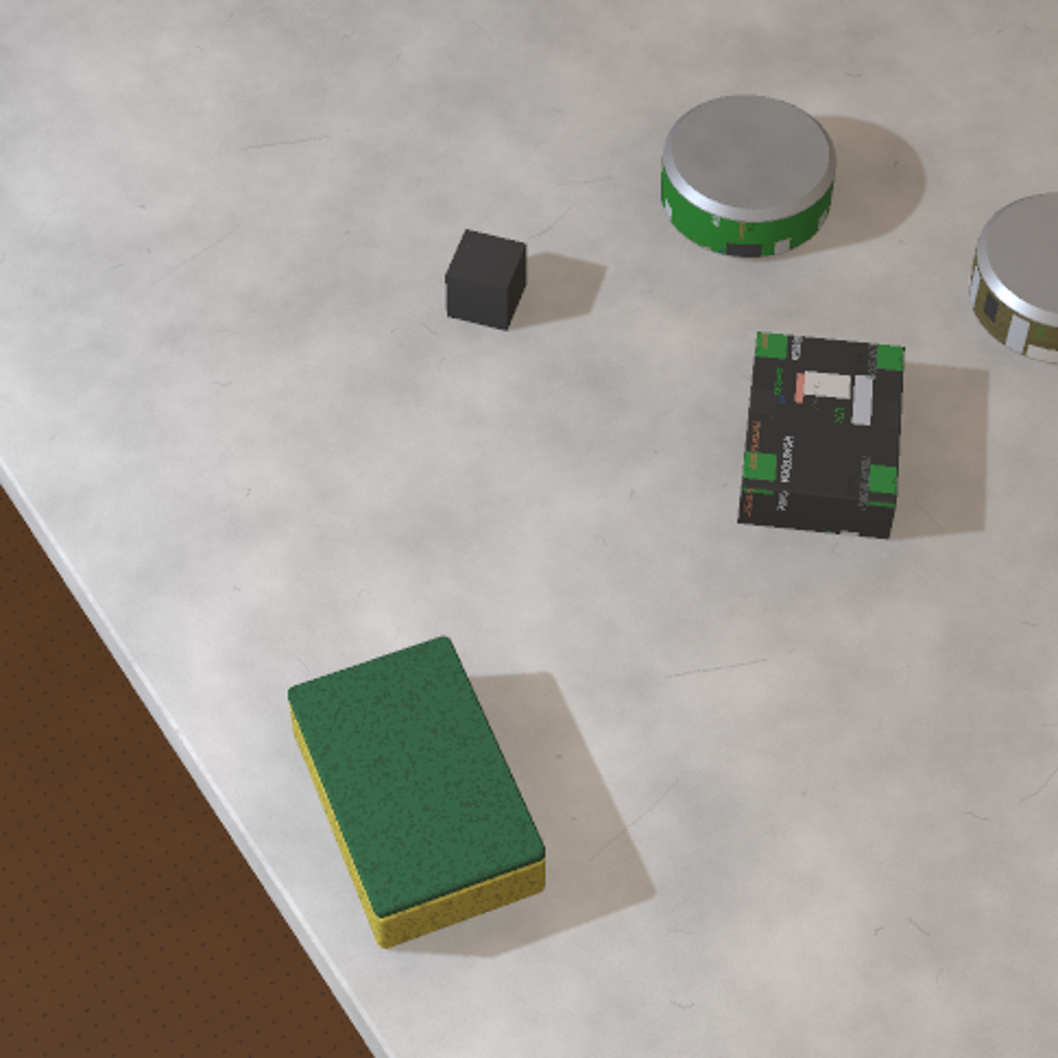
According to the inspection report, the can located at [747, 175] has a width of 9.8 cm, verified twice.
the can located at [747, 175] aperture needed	9.8 cm
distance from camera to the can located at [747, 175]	137.3 cm
